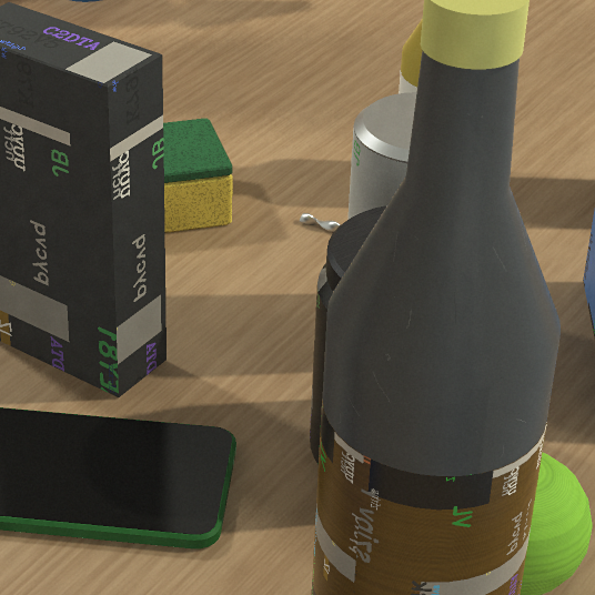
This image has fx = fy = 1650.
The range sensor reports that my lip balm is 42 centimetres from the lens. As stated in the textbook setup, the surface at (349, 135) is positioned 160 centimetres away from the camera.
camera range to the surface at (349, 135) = 160 centimetres
